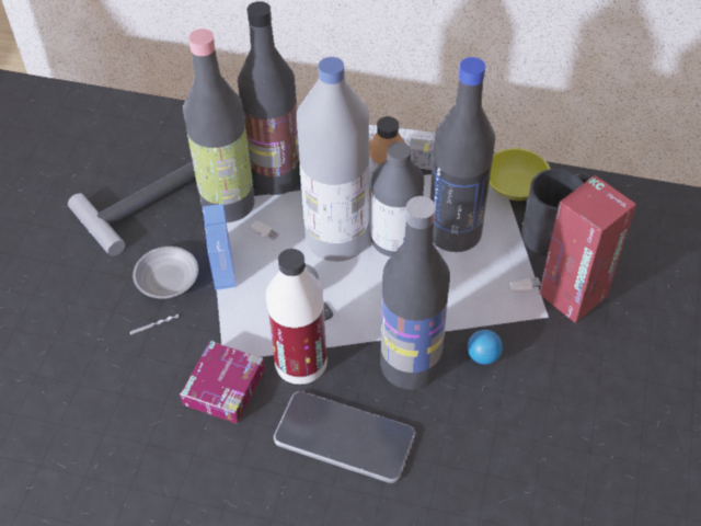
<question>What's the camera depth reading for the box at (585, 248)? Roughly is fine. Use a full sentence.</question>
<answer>The camera is separated from the box at (585, 248) by 121 cm.</answer>
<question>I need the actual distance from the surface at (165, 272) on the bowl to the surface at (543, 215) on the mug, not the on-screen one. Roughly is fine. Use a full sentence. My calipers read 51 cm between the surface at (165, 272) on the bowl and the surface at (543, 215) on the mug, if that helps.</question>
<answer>The vector from the surface at (165, 272) on the bowl to the surface at (543, 215) on the mug has a length of 51 cm.</answer>
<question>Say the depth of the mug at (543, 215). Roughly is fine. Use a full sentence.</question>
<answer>The distance from the camera to the mug at (543, 215) is 133 cm.</answer>
